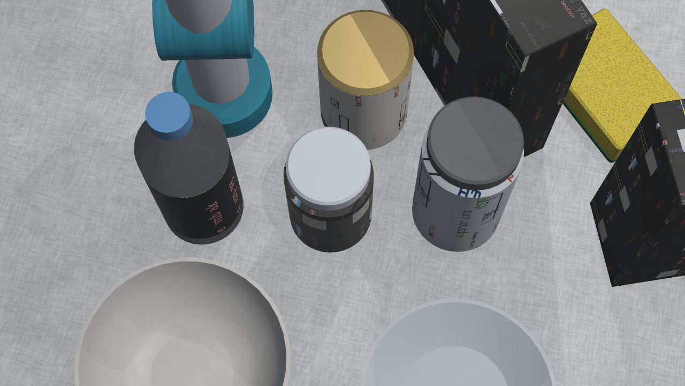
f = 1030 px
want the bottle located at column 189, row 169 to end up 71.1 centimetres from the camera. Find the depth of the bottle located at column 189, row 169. 71.6 centimetres
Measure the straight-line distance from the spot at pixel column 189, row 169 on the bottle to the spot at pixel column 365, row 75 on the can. 15.4 centimetres
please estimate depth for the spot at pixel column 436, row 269 83.3 centimetres
